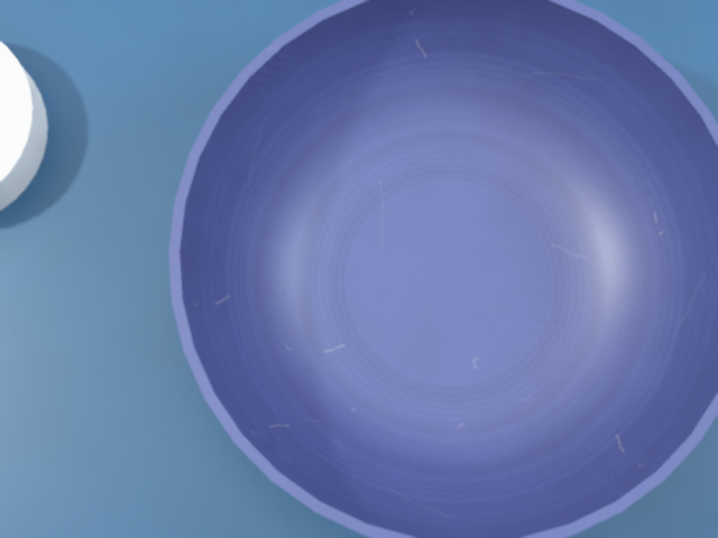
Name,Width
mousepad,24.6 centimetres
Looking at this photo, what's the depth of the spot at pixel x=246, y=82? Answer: The depth of the spot at pixel x=246, y=82 is 32.6 centimetres.
